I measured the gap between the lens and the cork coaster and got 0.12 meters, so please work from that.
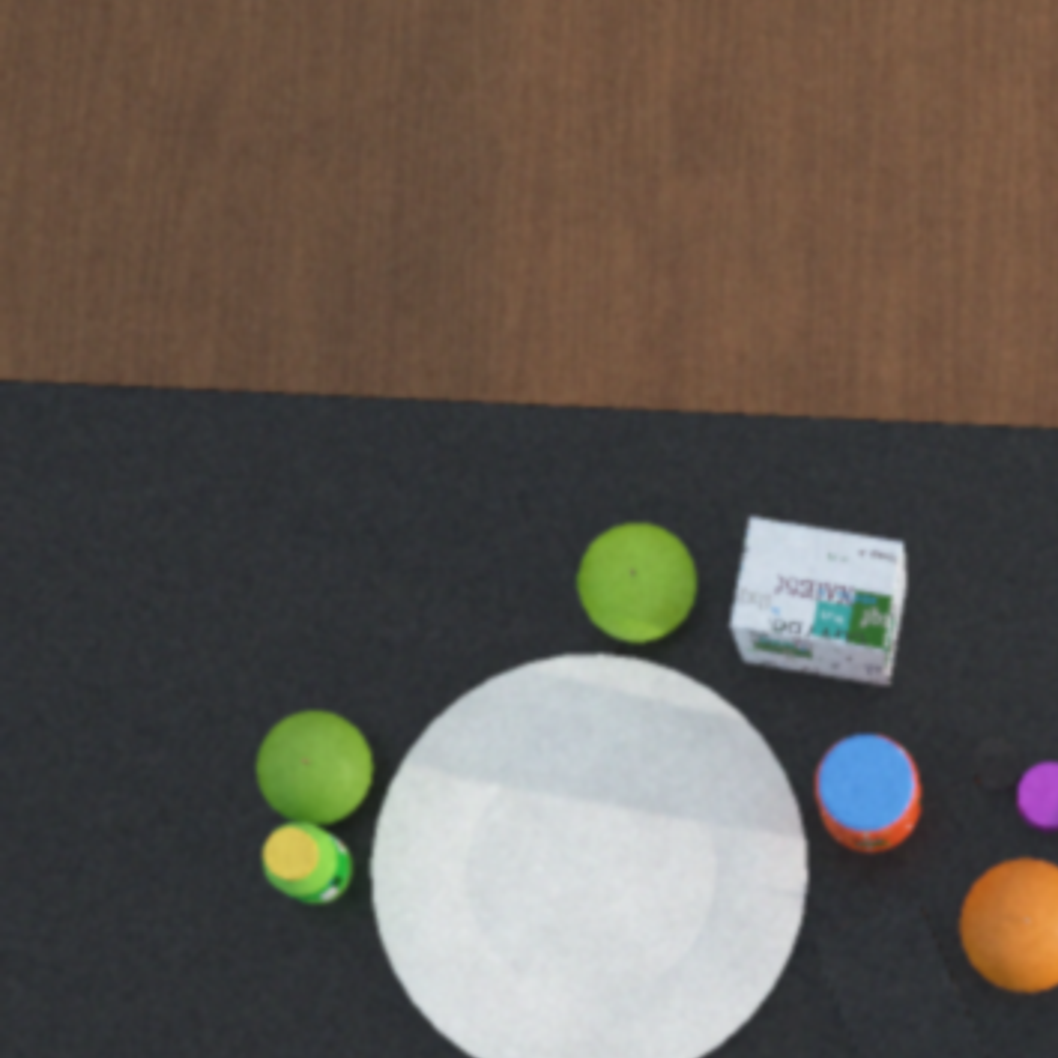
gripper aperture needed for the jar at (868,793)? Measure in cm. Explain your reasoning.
Depth ≈ 256.6 cm
Opposite edges: (817, 793), (919, 793)
Size in the image = 919 - 817 = 102 px
Focal length ≈ 4340 px
Actual size = depth * size in the image / focal length = 256.6 * 102 / 4340 = 6.0 cm
